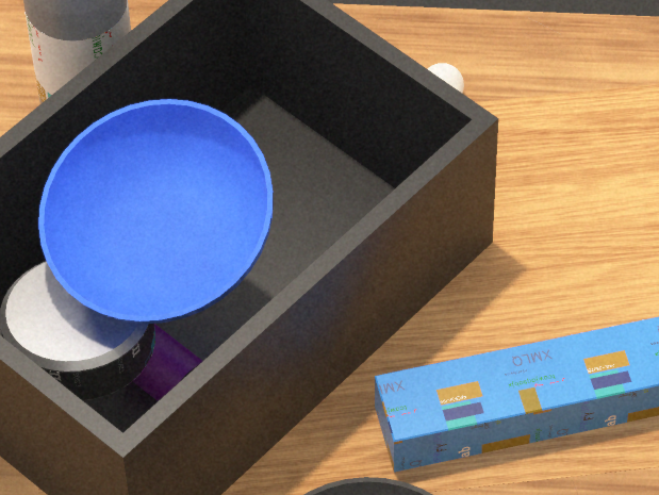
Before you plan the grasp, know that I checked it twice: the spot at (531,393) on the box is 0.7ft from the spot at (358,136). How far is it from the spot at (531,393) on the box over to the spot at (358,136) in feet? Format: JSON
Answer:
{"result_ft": 0.7}
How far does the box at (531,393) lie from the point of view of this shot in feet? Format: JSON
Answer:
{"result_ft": 5.3}
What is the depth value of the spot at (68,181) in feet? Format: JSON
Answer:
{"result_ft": 5.4}
